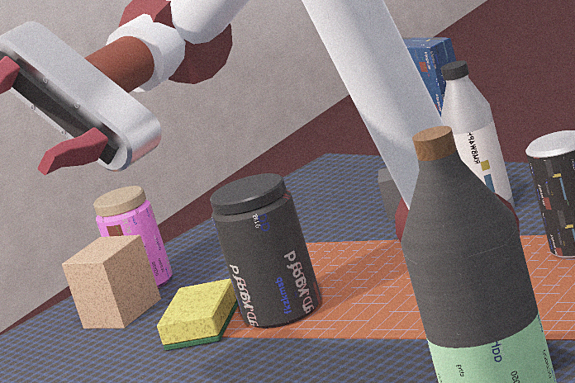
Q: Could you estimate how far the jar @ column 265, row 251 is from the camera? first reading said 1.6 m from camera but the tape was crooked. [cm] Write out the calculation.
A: Physical size ≈ 8.7 cm
Endpoints: (226, 262), (304, 239)
Apparent size = sqrt((304 - 226)^2 + (262 - 239)^2) = 81 px
Focal length ≈ 1700 px
Depth = focal length * physical size / apparent size = 1700 * 8.7 / 81 = 182.6 cm
